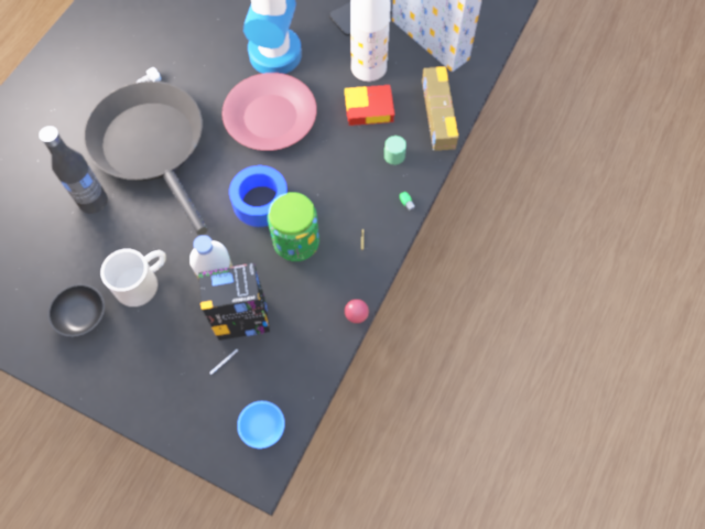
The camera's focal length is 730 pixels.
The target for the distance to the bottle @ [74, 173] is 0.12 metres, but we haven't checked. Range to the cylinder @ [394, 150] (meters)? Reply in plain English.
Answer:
It's 1.45 metres away.
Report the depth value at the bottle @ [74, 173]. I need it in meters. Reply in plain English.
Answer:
Its depth is about 1.32 metres.
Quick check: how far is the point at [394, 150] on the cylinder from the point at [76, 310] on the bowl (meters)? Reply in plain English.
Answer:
My estimate is 0.68 metres.
